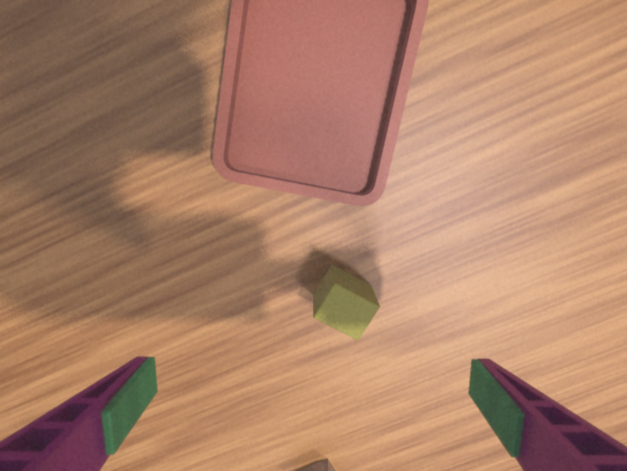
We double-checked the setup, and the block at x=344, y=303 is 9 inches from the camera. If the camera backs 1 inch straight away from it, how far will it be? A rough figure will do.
10 inches
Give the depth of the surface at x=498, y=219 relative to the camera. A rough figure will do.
about 10 inches
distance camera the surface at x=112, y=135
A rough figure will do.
about 9 inches
